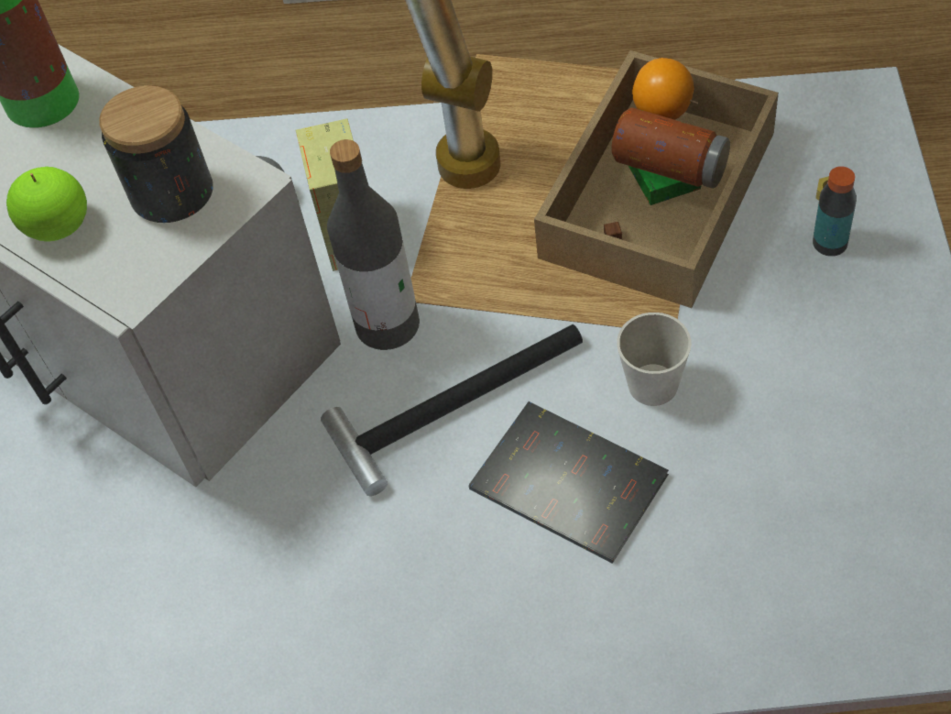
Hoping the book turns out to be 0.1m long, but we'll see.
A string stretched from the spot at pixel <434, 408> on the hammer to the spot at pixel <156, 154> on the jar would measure 0.4m.
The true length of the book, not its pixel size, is 0.2m.
